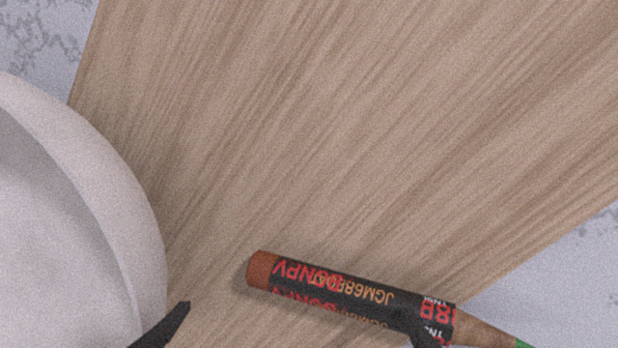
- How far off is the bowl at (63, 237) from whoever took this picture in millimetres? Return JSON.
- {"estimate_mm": 238}
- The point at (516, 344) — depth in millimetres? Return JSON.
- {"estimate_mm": 150}
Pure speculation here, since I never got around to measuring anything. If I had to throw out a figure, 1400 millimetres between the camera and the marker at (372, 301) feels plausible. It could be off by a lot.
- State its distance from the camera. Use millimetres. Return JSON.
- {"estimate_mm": 161}
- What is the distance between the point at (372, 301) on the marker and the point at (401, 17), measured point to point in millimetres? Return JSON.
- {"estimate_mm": 112}
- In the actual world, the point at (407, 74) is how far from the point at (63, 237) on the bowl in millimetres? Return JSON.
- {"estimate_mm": 227}
